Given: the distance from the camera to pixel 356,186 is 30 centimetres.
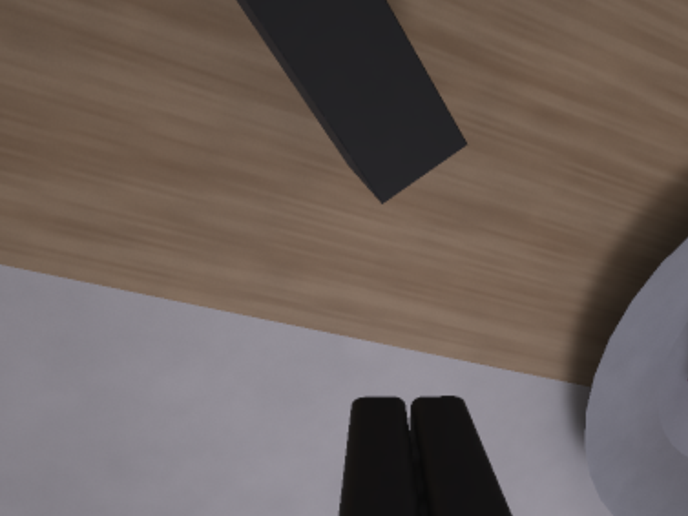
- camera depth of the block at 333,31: 20.4 centimetres
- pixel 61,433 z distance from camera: 32.1 centimetres
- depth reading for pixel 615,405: 37.6 centimetres
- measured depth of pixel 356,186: 30 centimetres
